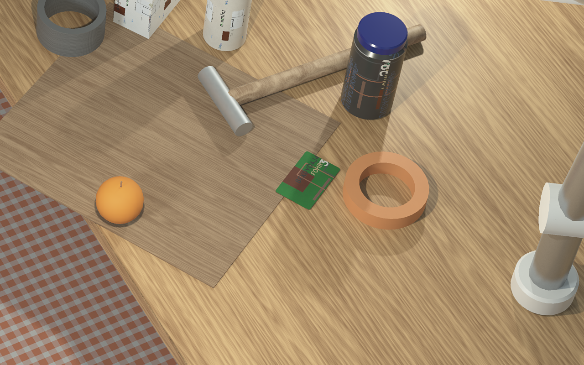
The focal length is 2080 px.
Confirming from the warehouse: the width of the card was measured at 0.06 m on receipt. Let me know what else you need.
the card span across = 0.06 m
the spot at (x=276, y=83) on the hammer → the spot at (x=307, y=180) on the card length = 0.18 m
